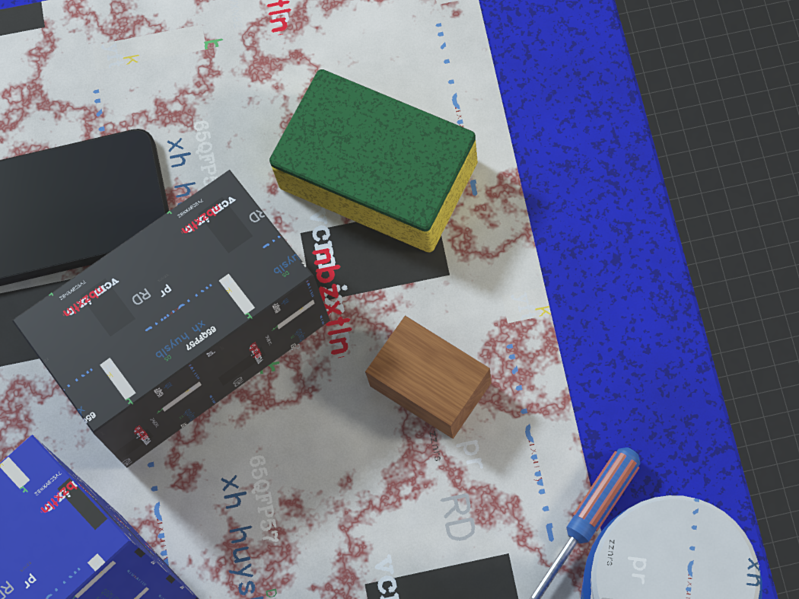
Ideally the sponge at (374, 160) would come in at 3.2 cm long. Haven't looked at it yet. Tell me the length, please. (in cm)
9.8 cm.
